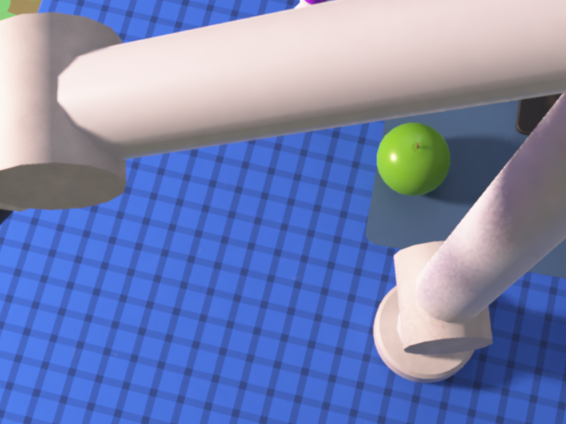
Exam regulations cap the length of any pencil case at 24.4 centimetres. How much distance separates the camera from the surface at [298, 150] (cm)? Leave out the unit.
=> 129.2
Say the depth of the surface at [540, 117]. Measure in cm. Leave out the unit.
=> 129.1
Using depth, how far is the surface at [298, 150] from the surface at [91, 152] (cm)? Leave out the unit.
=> 68
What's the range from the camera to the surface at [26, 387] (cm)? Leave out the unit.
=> 121.4
